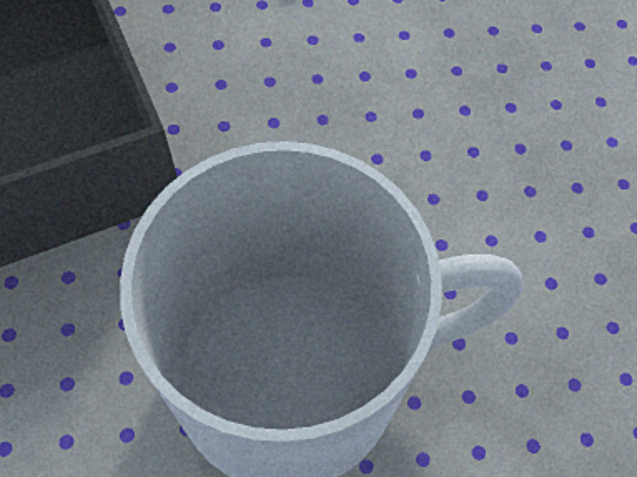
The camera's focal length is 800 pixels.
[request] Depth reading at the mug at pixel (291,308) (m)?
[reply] 0.323 m.
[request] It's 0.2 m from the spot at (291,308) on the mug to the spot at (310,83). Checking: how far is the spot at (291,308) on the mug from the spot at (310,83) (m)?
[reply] 0.2 m.
